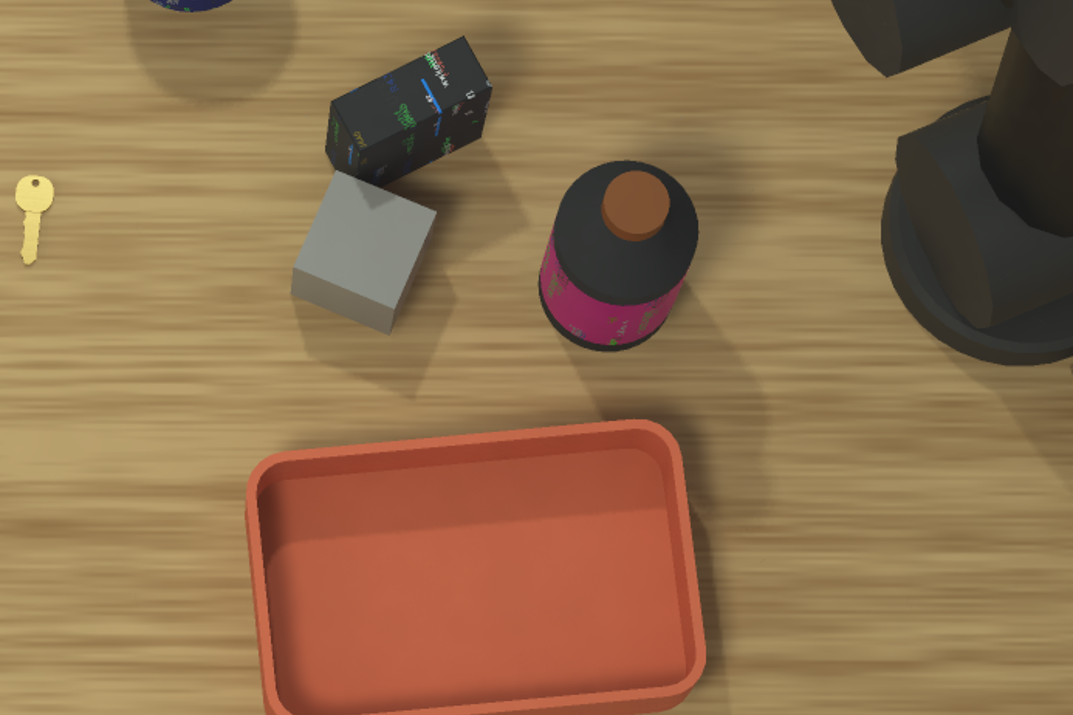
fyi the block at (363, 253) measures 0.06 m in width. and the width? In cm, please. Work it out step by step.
Actual size = 6.0 cm, as given
No estimate is needed, so the answer is 6.0 cm.
